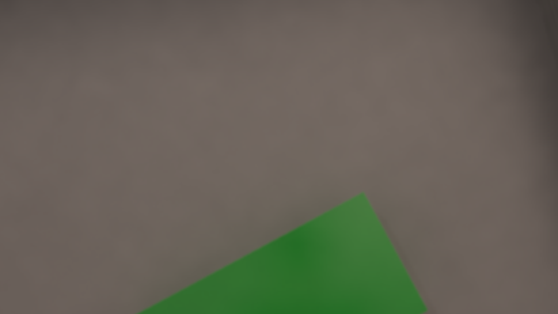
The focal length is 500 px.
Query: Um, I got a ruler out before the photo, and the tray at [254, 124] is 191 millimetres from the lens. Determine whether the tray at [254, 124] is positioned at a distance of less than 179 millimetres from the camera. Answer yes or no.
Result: no
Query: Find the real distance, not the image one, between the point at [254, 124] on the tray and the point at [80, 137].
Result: 63 millimetres
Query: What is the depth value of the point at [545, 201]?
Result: 181 millimetres
